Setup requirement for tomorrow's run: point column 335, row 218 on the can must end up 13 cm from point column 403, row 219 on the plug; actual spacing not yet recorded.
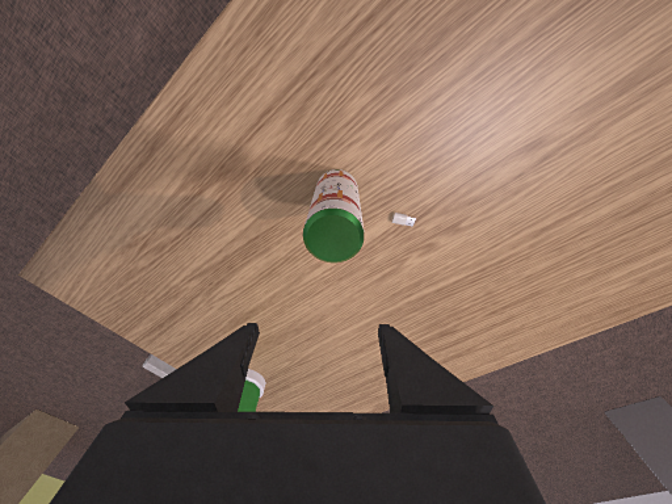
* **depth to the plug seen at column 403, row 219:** 35 cm.
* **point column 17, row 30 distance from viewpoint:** 86 cm.
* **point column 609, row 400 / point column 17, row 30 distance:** 355 cm.
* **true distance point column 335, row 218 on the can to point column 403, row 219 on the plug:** 16 cm.
